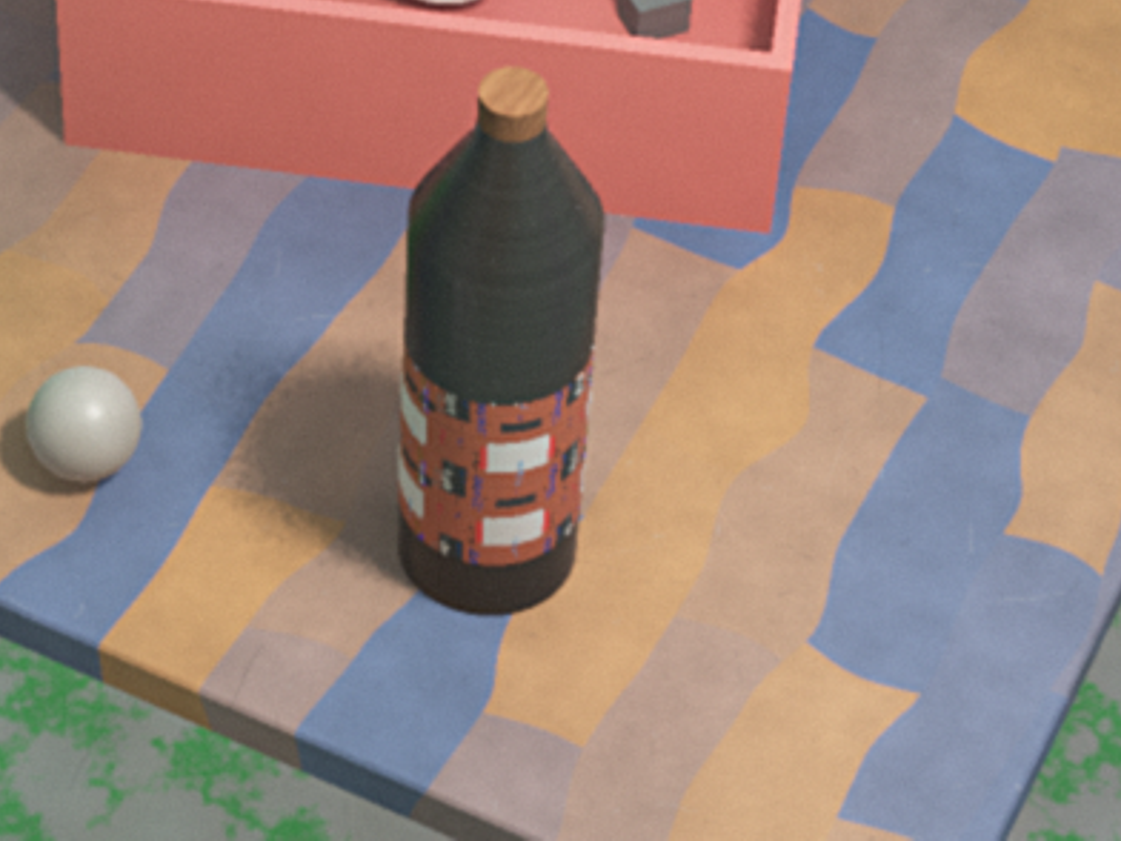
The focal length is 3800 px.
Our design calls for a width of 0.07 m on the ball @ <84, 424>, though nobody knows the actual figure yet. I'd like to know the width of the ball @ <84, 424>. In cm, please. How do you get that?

Distance ≈ 185.7 cm
Edge pixels: (27, 423), (138, 423)
Size in the image = 138 − 27 = 111 px
Physical size = distance × size in the image ÷ focal length = 185.7 × 111 ÷ 3800 = 5.4 cm
